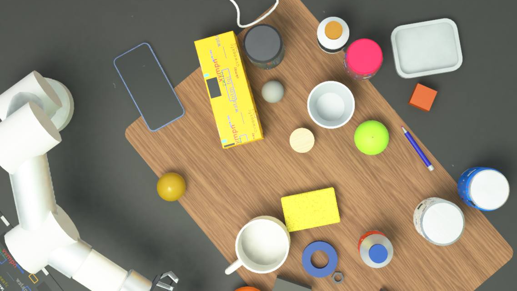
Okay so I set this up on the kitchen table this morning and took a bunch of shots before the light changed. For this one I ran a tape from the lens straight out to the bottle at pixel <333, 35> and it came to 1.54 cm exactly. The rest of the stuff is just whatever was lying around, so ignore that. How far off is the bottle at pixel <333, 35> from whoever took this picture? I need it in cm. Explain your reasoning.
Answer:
1.54 cm can't be right, so I'll go by the picture.
Real size: about 5.3 cm
Endpoints: (317, 35), (348, 35)
Size in pixels = 348 - 317 = 31 px
Focal length: about 920 px
Distance from the camera = focal length * real size / size in pixels = 920 * 5.3 / 31 = 157.3 cm
